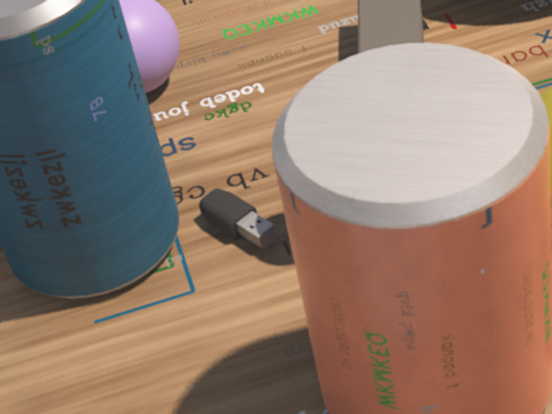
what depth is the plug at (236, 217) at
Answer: Approximately 19 in.
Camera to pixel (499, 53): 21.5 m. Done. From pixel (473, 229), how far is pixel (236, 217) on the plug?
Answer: About 6.4 in apart.
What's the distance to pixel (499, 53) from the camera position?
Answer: About 21.5 in, going by the photo. Is 21.5 m a typo?
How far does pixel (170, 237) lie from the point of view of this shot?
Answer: 19 in.
